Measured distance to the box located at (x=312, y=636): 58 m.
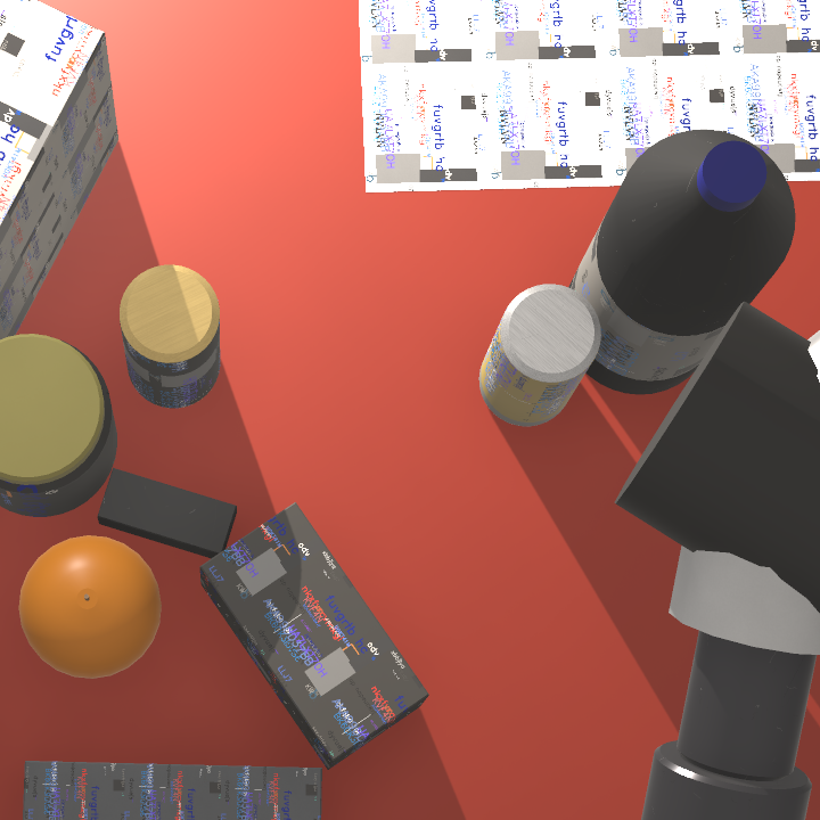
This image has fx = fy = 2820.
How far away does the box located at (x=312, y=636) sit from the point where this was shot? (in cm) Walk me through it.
58 m can't be right, so I'll go by the picture.
Physical span: about 6.6 cm
Edges: (260, 670), (363, 600)
Apparent span = sqrt((363 - 260)^2 + (670 - 600)^2) = 125 px
Distance from the camera = focal length * physical span / apparent span = 2820 * 6.6 / 125 = 148.9 cm
